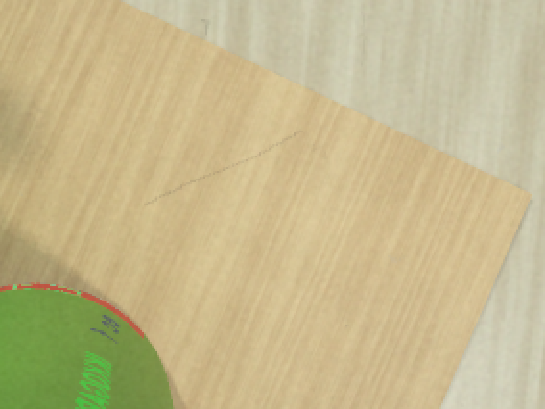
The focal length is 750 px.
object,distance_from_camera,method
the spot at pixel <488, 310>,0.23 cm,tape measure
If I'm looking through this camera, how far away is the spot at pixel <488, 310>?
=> Roughly 0.228 m. The 0.23 cm figure must have the wrong number or unit.
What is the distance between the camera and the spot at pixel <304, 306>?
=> 0.215 m.
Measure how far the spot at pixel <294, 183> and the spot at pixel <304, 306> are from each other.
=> 0.035 m.
